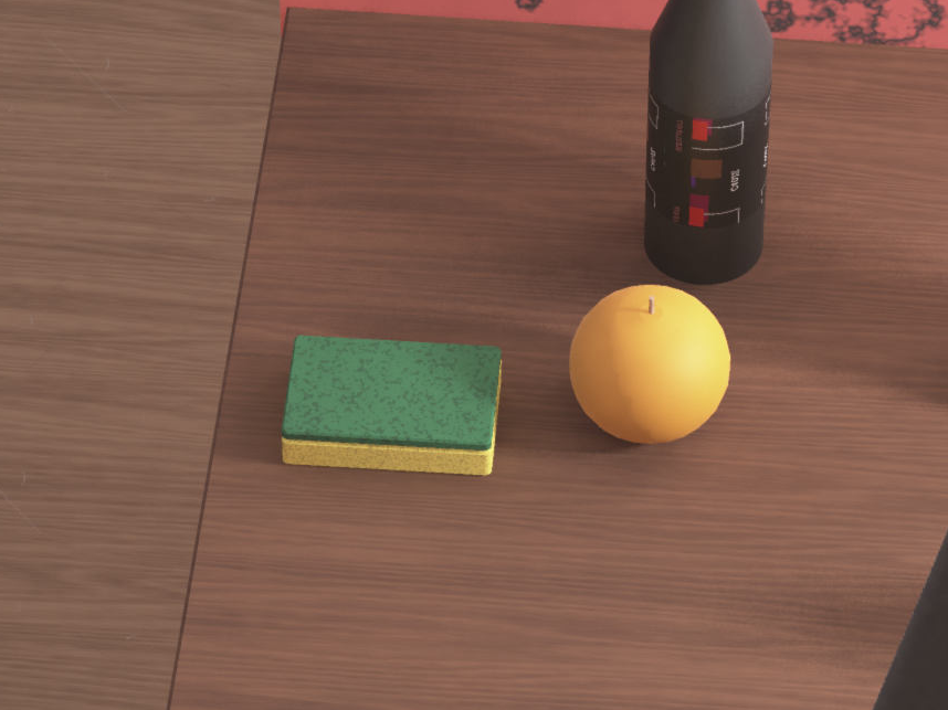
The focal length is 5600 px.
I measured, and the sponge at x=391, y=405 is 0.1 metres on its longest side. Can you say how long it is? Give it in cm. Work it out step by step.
True span = 10.0 cm (as stated)
There's nothing to calculate: the length is 10.0 cm.
